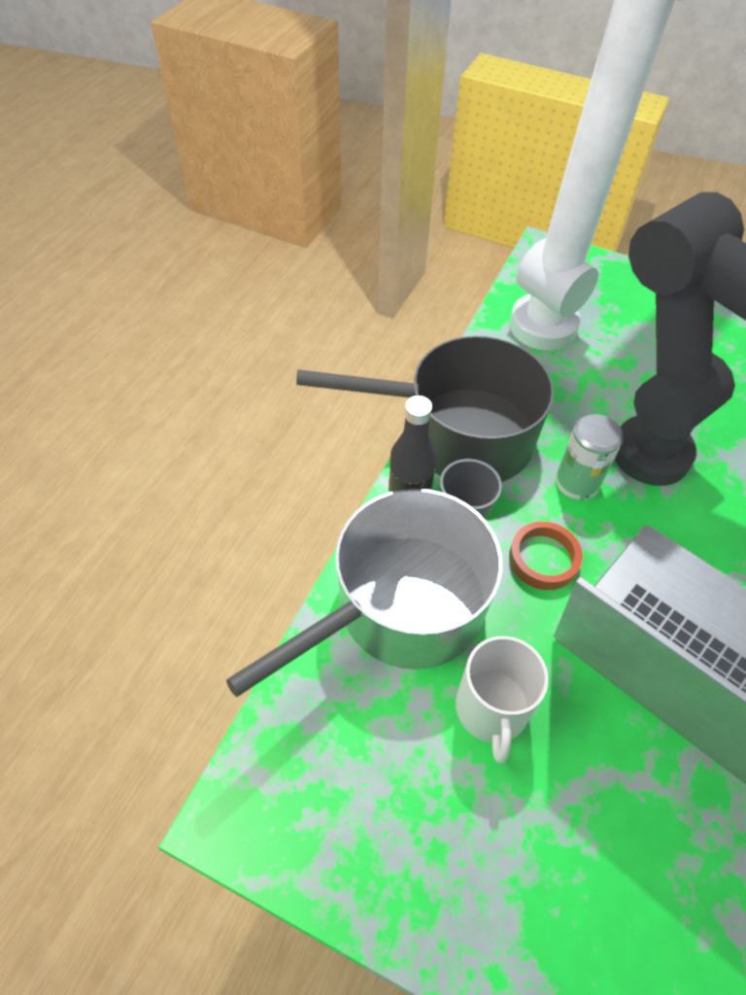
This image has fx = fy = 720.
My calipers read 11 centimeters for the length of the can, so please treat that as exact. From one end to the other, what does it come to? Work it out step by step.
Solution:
Real size ≈ 11.0 cm (as stated)
No estimate is needed, so the answer is 11.0 cm.
